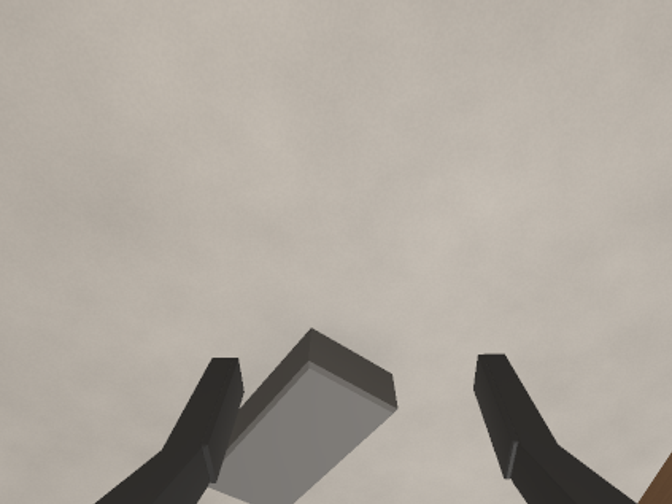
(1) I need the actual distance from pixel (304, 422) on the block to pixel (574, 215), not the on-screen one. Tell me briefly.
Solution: Somewhere around 10.5 cm.
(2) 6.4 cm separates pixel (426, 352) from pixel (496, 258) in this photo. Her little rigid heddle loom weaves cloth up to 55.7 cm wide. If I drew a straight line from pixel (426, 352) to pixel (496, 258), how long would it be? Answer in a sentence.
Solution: I get 6.4 cm.
